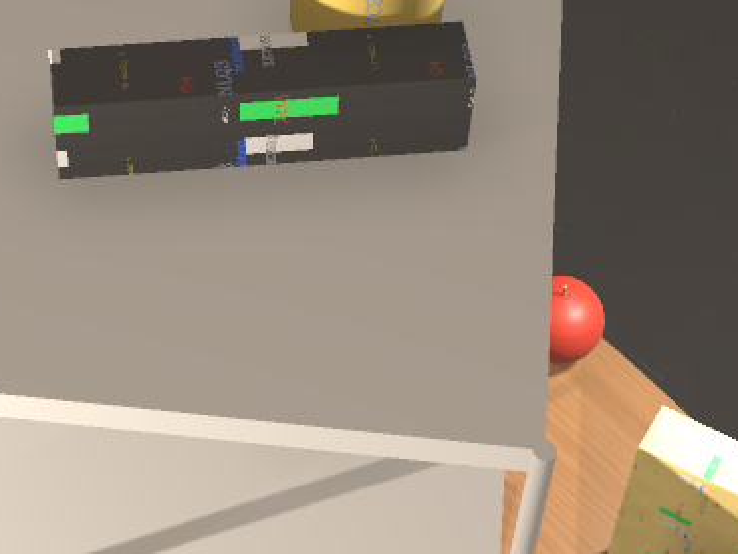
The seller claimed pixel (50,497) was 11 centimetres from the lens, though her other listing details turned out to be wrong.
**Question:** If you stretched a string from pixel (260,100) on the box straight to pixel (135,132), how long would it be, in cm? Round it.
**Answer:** 6 centimetres.

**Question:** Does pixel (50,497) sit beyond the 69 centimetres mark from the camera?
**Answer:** Yes.

